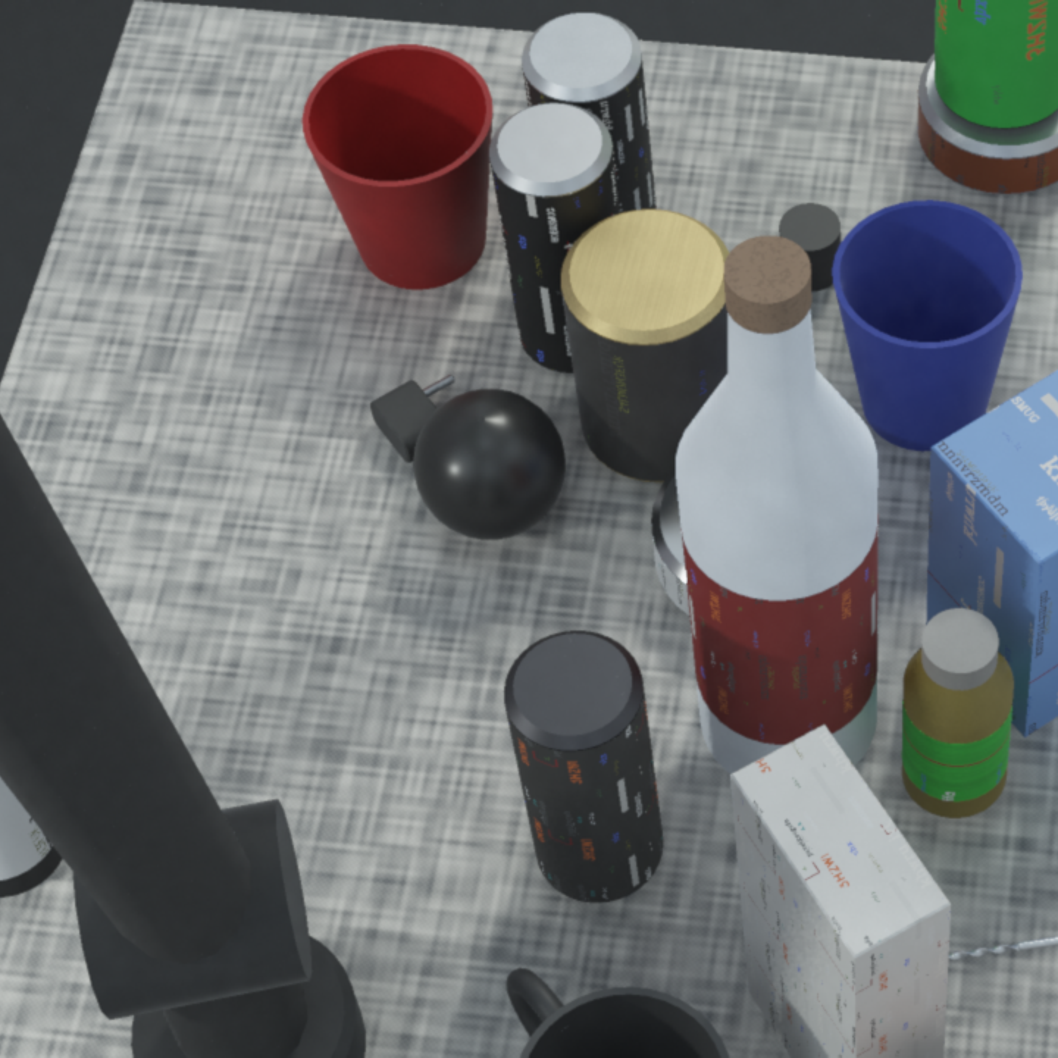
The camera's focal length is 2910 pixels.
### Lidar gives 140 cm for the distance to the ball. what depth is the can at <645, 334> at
around 137.4 cm

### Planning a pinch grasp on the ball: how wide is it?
around 7.3 cm

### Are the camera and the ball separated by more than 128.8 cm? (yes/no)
yes

